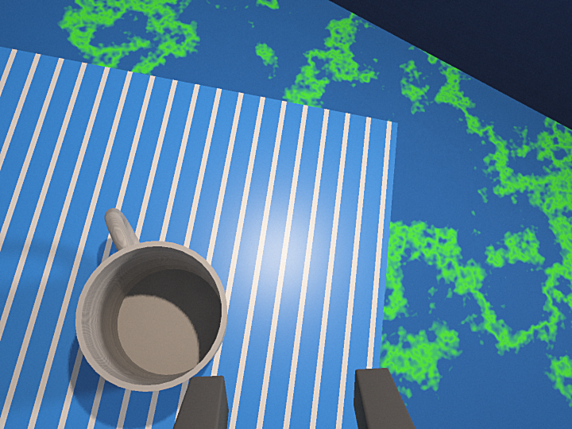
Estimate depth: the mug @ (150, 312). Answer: 32 cm
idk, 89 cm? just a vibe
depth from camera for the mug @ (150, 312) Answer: 32 cm
